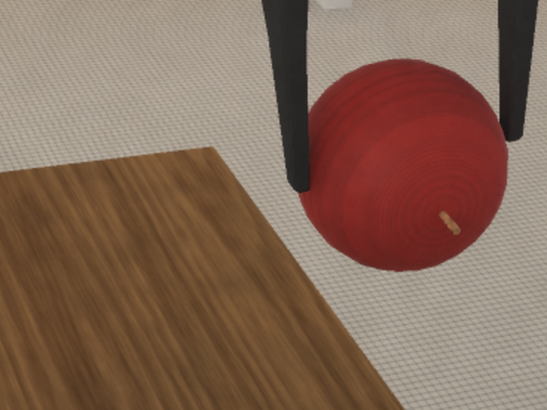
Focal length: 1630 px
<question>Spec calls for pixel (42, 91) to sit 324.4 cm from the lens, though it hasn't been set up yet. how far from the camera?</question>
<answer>277.2 cm, roughly.</answer>
